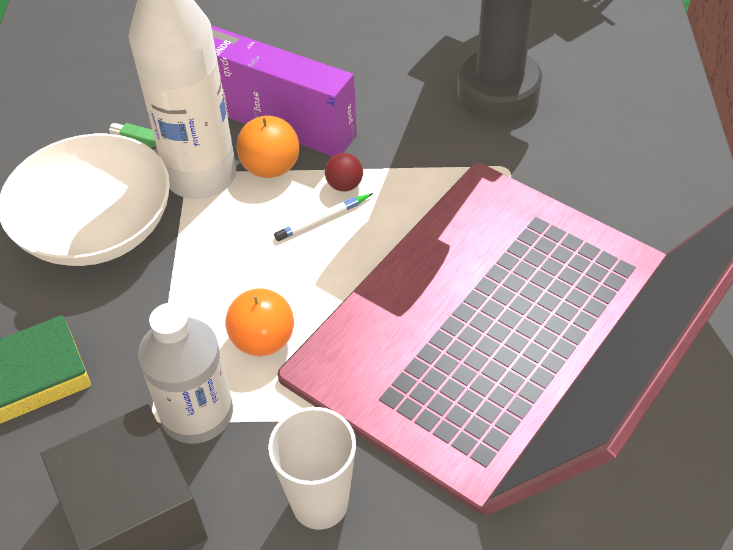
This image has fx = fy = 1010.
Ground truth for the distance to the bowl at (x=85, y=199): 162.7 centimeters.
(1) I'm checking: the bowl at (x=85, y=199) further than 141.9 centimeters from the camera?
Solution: yes
